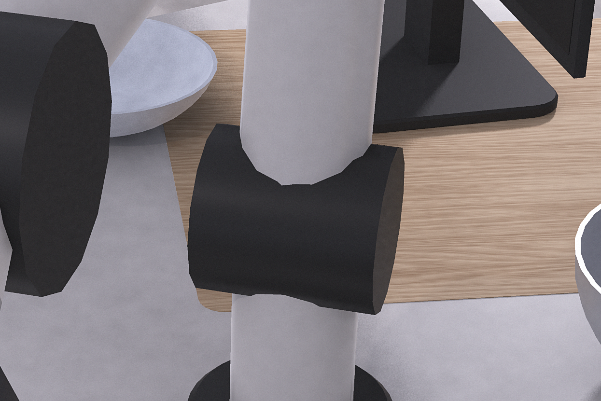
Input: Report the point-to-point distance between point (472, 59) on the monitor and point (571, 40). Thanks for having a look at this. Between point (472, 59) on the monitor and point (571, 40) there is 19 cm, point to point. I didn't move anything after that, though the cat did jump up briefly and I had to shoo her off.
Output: 19 cm
